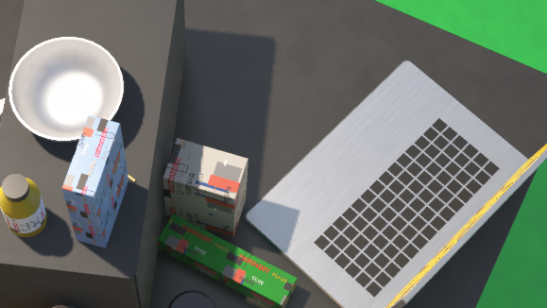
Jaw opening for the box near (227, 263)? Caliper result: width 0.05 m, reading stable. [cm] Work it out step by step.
Actual span ≈ 5.0 cm (given)
There's nothing to calculate: the width is 5.0 cm.
